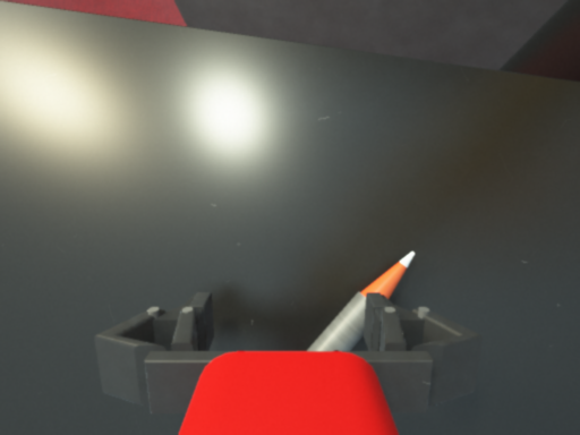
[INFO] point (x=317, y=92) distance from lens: 0.206 m
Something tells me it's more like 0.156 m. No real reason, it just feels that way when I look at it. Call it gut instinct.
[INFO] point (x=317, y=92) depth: 0.206 m
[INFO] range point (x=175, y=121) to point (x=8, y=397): 0.19 m
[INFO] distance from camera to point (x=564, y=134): 0.194 m
